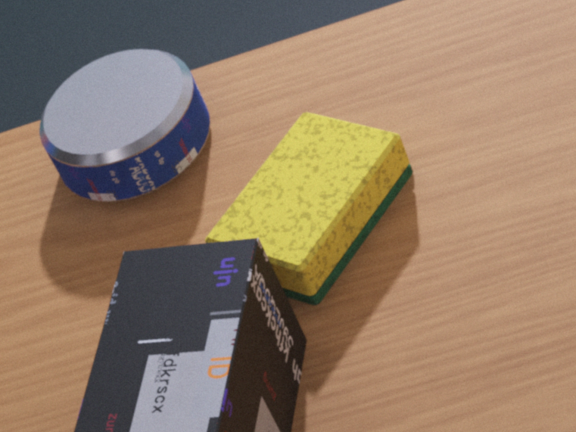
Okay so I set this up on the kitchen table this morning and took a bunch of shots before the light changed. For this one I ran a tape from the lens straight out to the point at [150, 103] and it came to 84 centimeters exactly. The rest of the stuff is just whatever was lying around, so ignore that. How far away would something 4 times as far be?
336 centimeters
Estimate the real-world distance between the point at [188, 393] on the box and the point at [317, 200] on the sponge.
roughly 14.8 centimeters
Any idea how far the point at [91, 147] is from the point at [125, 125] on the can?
roughly 2 centimeters
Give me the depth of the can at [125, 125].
roughly 83.4 centimeters
